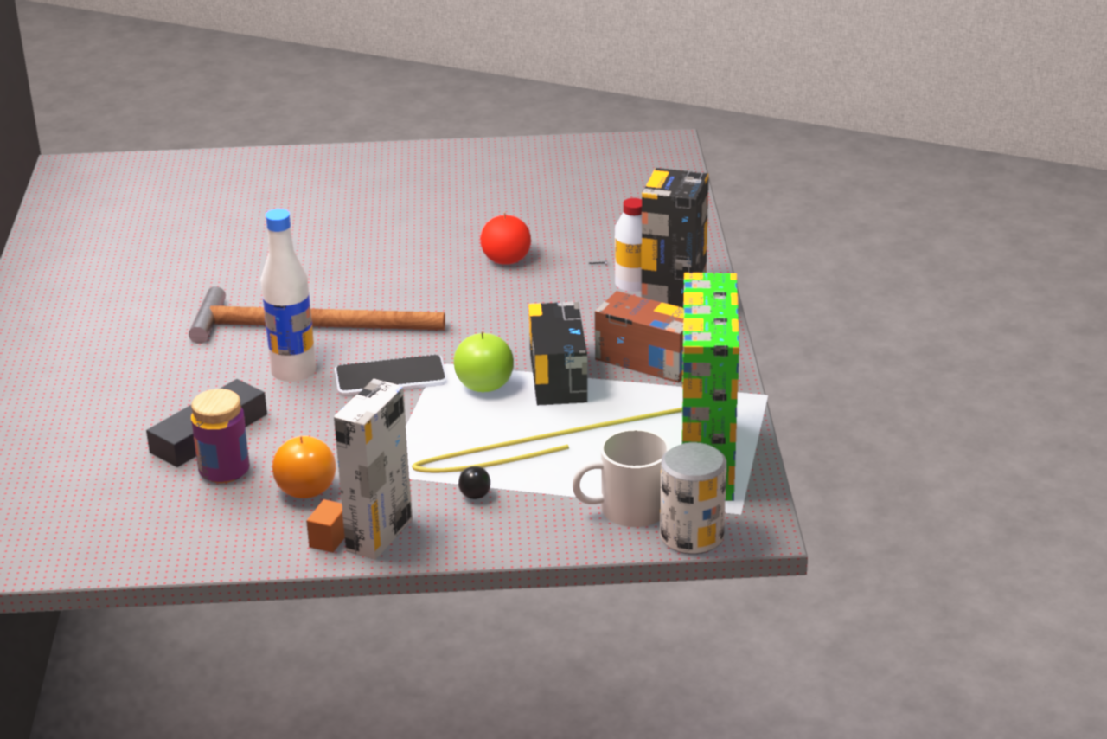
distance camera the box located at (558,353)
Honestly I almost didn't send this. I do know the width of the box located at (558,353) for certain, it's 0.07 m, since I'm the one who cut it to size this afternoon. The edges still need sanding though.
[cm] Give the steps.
Real size = 7.0 cm (given)
Endpoints: (530, 355), (586, 351)
Apparent size = sqrt((586 - 530)**2 + (355 - 351)**2) = 56 px
Focal length ~ 2020 px
Distance = focal length * real size / apparent size = 2020 * 7.0 / 56 = 252.5 cm
